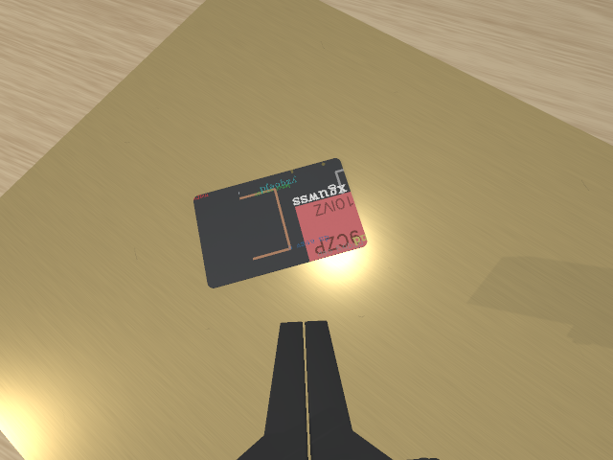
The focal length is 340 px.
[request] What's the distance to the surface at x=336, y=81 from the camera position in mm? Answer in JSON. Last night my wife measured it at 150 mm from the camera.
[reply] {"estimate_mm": 150}
